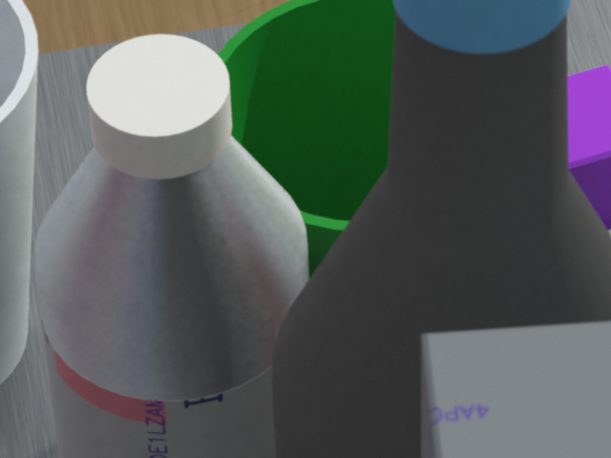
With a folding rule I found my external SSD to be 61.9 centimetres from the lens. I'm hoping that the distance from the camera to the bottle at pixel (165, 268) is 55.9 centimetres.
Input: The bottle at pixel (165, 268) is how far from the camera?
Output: 73 centimetres.
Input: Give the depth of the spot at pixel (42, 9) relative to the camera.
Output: 225.4 centimetres.
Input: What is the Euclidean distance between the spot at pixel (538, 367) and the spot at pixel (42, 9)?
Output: 178.1 centimetres.
